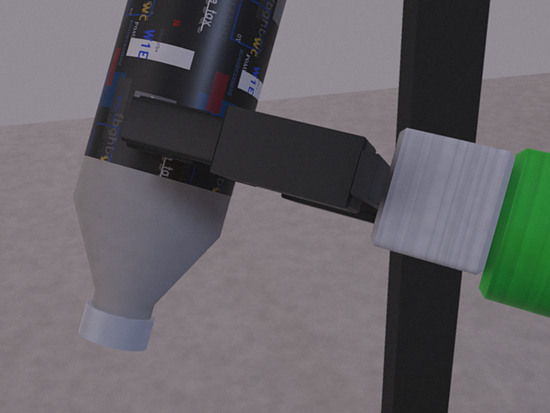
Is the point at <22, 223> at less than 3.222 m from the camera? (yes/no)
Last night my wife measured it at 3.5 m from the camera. no
